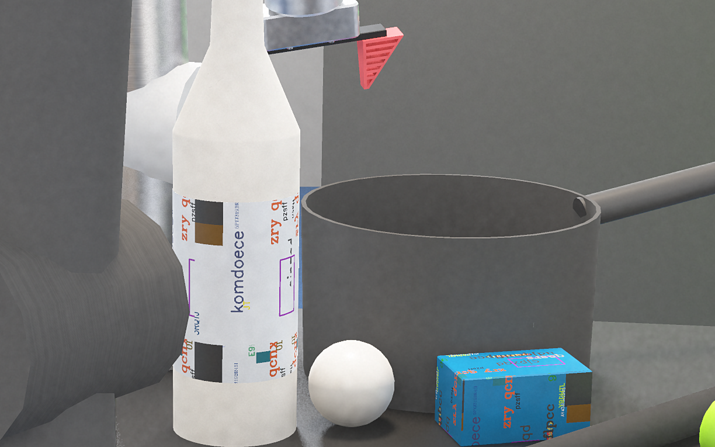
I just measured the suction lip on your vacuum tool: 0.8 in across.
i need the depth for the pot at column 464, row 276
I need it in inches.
roughly 49.3 in
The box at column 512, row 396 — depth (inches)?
roughly 47.8 in
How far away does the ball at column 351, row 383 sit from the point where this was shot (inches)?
roughly 47.9 in
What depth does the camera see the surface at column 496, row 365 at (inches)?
roughly 48.5 in
